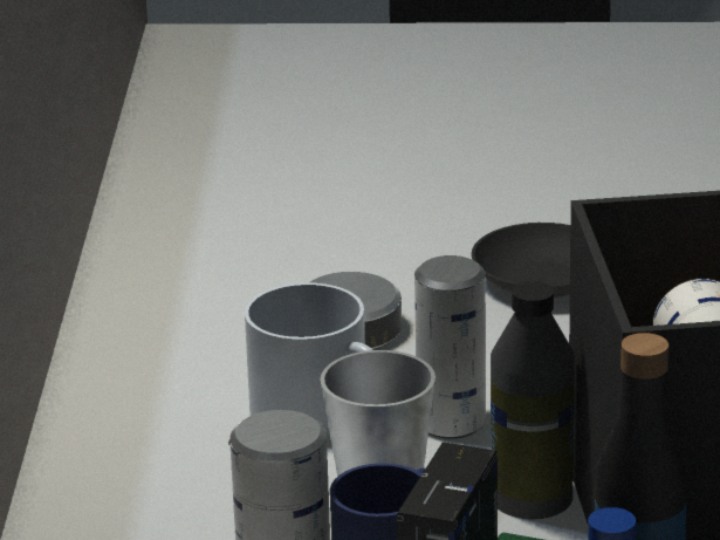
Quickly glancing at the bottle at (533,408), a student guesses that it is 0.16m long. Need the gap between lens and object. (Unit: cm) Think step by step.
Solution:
True size ≈ 17.8 cm
Edges: (532, 281), (532, 518)
Size in the image = 518 - 281 = 237 px
Focal length ≈ 2830 px
Depth = focal length × true size / size in the image = 2830 × 17.8 / 237 = 212.5 cm
